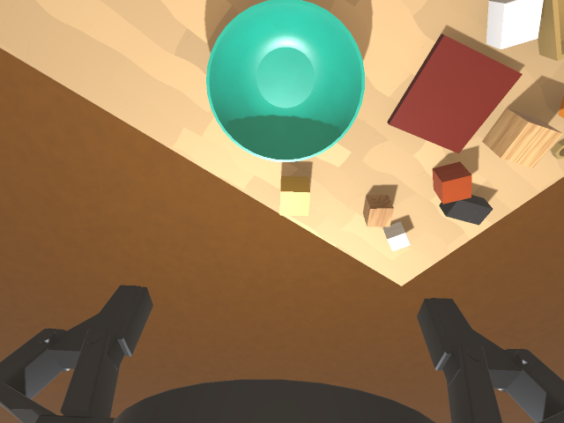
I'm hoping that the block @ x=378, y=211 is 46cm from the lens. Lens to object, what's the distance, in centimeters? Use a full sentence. Measured from the camera, the block @ x=378, y=211 is 44cm away.
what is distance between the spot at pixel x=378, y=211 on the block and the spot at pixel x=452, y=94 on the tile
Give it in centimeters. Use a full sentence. Taking depth into account, the spot at pixel x=378, y=211 on the block and the spot at pixel x=452, y=94 on the tile are 16cm apart.
